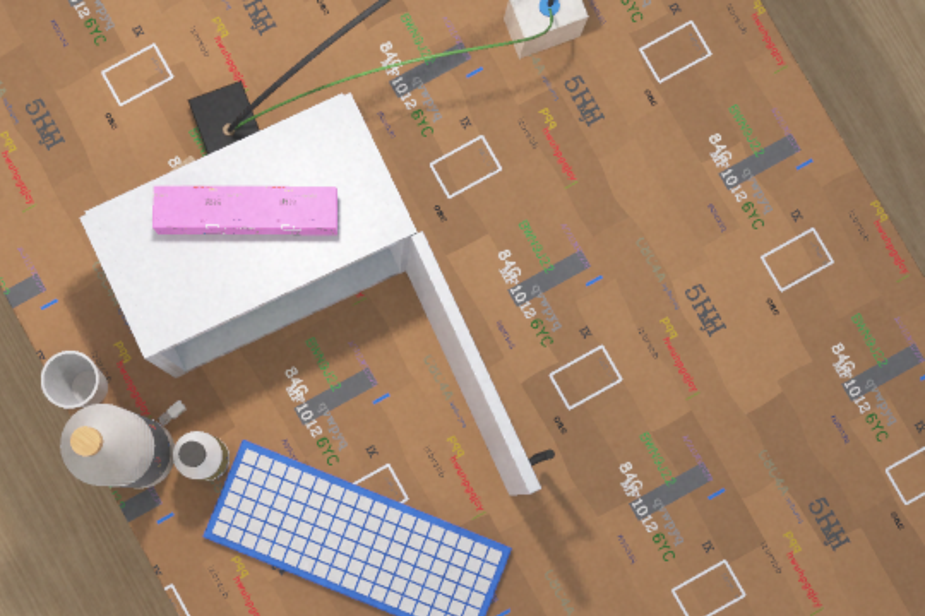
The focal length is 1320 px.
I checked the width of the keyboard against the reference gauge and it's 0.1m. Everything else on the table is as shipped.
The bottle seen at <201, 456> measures 0.04m across.
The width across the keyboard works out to 0.1m.
